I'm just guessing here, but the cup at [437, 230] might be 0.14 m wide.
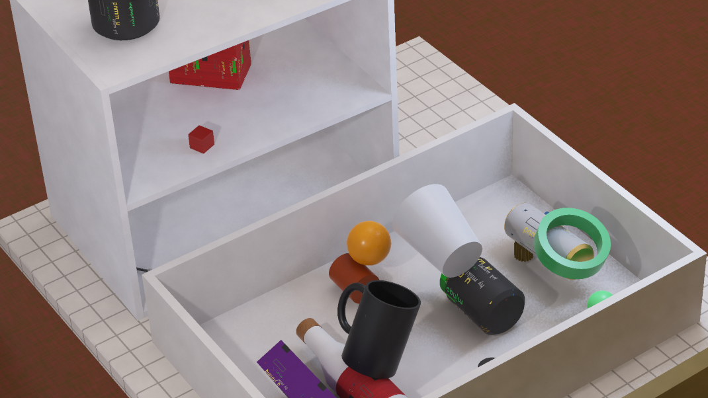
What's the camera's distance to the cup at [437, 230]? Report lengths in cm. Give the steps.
Physical size ≈ 7.5 cm
Edges: (419, 252), (460, 211)
Size in pixels = √((460 − 419)² + (252 − 211)²) = 58 px
Focal length ≈ 1840 px
Distance from the camera = focal length × physical size / size in pixels = 1840 × 7.5 / 58 = 237.9 cm
